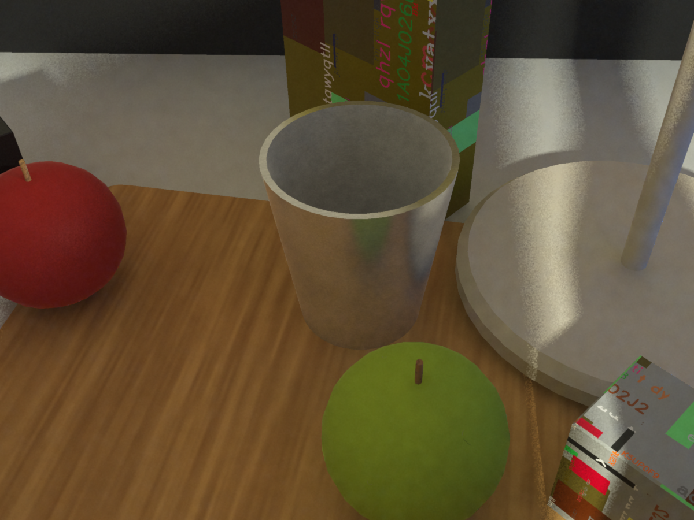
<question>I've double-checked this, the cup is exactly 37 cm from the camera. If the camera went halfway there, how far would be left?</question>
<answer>18.5 cm</answer>
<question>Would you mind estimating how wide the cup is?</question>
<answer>around 8.9 cm</answer>
